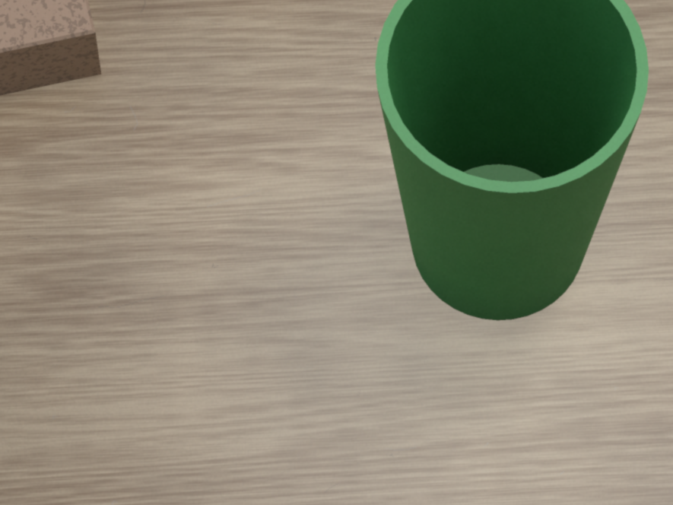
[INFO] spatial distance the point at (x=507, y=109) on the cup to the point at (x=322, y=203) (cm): 6.3
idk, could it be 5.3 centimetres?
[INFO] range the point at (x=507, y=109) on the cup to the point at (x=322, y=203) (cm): 6.3
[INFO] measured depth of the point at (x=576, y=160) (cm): 109.7
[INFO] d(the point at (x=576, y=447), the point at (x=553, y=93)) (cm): 9.8
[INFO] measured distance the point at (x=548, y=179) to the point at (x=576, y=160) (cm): 9.5
